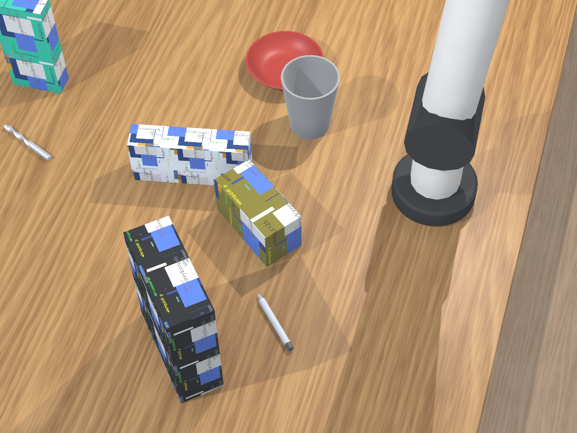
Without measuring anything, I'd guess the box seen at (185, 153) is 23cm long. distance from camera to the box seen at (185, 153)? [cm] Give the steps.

Actual size ≈ 18.0 cm
Opposite edges: (128, 151), (251, 159)
Size in pixels = √((251 − 128)² + (159 − 151)²) = 123 px
Focal length ≈ 1130 px
Depth = focal length × actual size ÷ size in pixels = 1130 × 18.0 ÷ 123 = 165.4 cm
